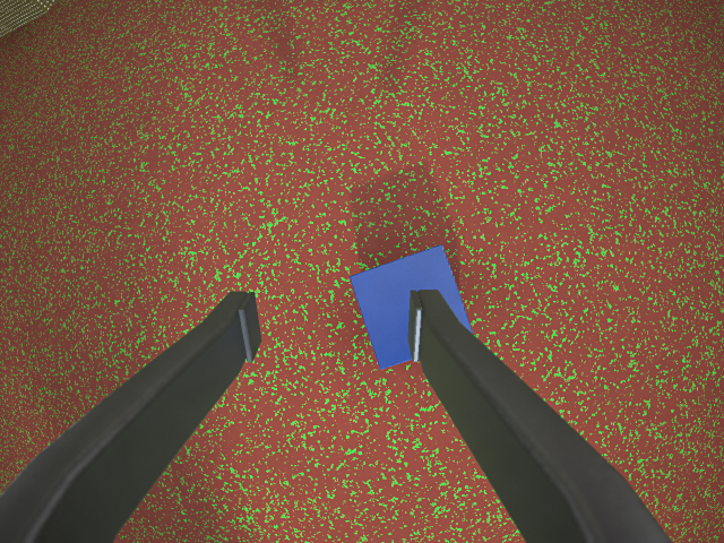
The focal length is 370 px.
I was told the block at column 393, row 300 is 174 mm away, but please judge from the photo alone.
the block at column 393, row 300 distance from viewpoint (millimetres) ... 205
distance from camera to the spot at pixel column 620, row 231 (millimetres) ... 242
